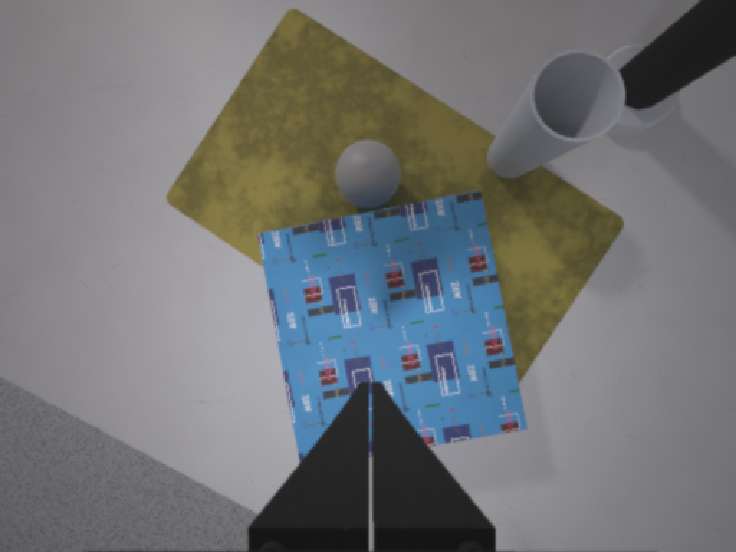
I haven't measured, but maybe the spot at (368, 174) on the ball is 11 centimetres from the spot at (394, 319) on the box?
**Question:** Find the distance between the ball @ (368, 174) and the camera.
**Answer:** 26.1 centimetres.

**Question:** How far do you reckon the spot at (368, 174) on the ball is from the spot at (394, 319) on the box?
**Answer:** 13.5 centimetres.

